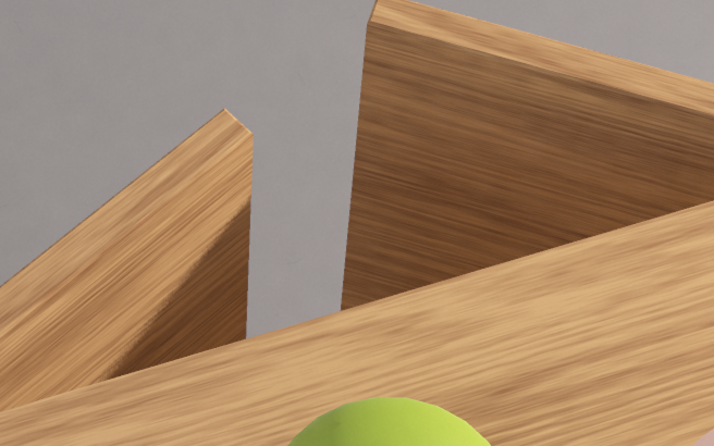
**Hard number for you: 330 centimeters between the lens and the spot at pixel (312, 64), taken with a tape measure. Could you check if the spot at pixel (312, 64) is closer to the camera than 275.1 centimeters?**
no

